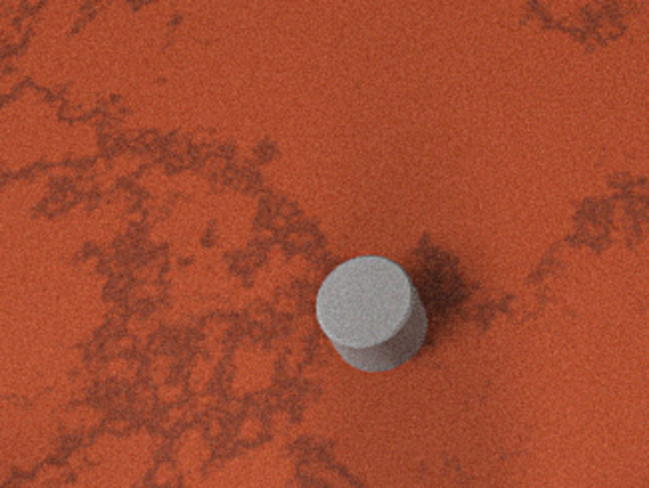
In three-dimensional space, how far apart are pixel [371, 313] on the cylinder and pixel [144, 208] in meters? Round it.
0.14 m

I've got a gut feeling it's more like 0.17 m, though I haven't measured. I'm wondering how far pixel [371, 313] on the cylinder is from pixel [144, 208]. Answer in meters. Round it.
0.14 m

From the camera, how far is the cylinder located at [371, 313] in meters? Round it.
0.37 m

